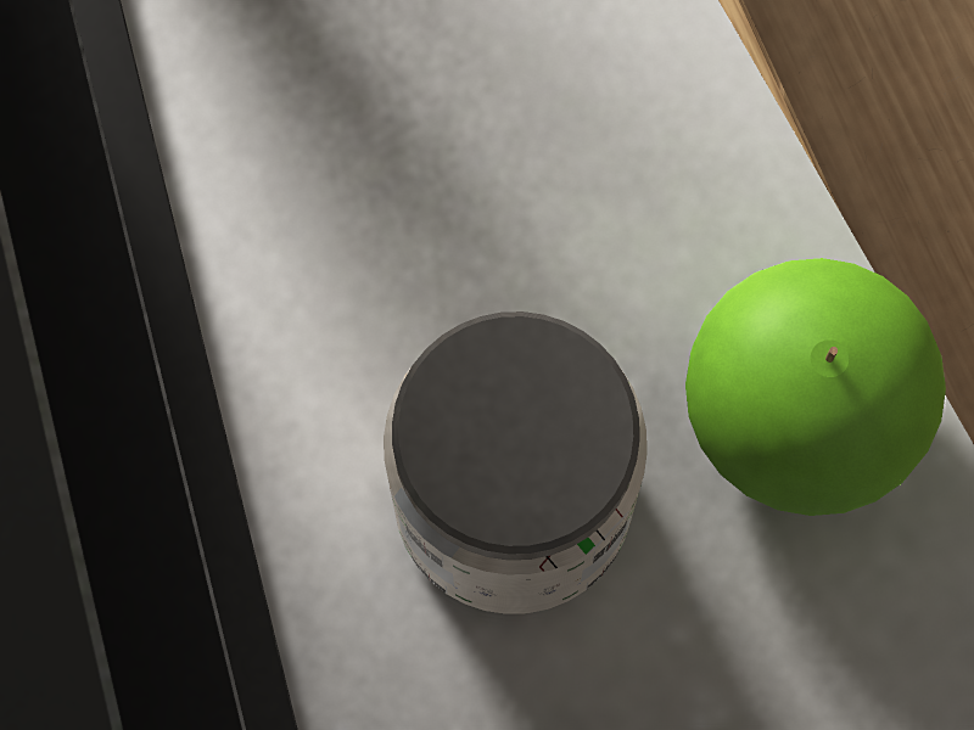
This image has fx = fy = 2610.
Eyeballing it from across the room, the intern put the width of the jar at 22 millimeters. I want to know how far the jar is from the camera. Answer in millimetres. 757 millimeters
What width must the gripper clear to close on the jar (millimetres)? 78 millimeters
